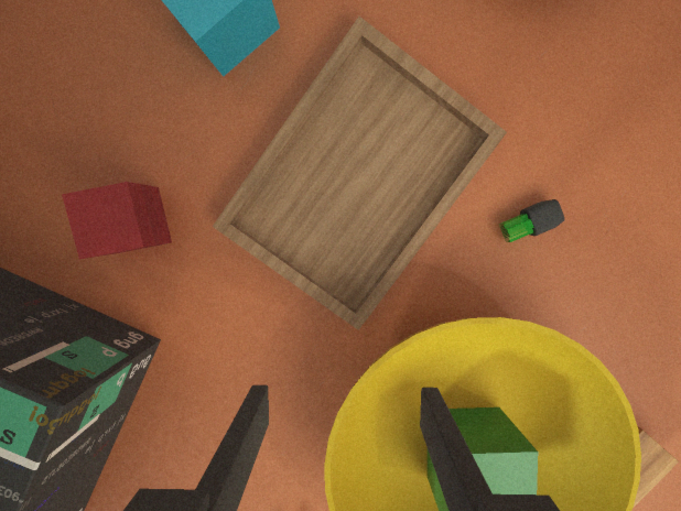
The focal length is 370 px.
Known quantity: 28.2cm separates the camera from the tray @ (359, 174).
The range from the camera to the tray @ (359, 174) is 28.2cm.
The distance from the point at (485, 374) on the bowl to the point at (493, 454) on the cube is 6.7cm.
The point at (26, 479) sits 19.4cm from the camera.
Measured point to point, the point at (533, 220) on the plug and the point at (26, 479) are 34.5cm apart.
